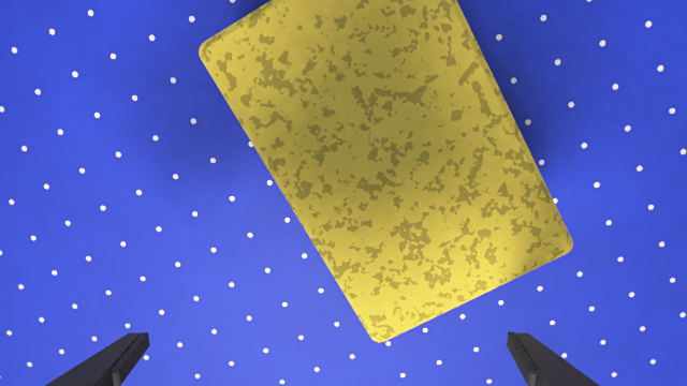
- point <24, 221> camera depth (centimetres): 19.3
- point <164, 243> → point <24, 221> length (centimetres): 5.4
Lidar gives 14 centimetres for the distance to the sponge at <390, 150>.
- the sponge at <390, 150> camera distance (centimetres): 14
